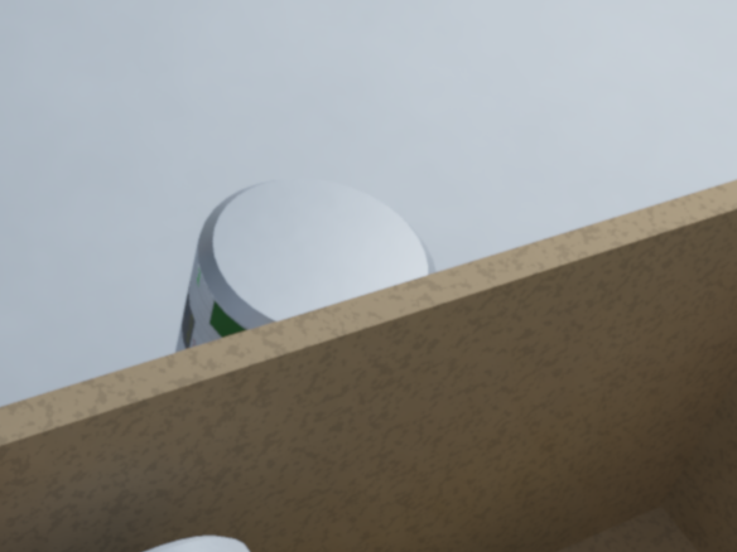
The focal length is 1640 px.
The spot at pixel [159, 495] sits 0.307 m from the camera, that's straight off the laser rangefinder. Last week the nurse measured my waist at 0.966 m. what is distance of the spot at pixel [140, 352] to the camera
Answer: 0.462 m.
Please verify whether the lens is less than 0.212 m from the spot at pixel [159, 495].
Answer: No.
